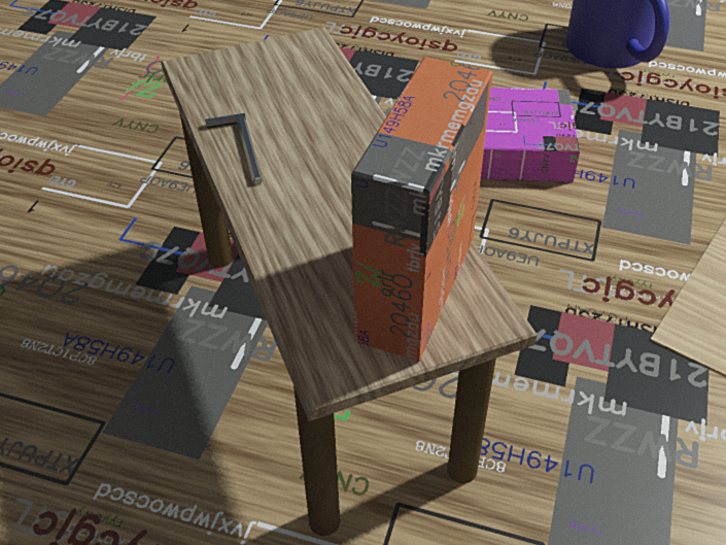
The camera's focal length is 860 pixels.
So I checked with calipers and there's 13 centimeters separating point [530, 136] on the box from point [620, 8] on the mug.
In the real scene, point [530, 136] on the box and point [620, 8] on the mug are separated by 13 centimeters, point to point.
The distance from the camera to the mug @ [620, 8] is 56 centimeters.
